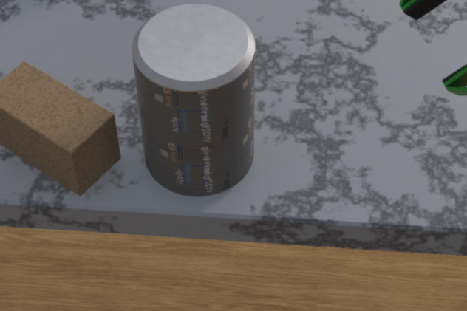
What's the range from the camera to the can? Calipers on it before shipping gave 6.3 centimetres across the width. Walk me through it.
Actual size ≈ 6.3 cm (from the question)
Edges: (138, 100), (254, 100)
Apparent size = 254 − 138 = 116 px
Focal length ≈ 990 px
Distance from the camera = focal length × actual size / apparent size = 990 × 6.3 / 116 = 53.8 cm
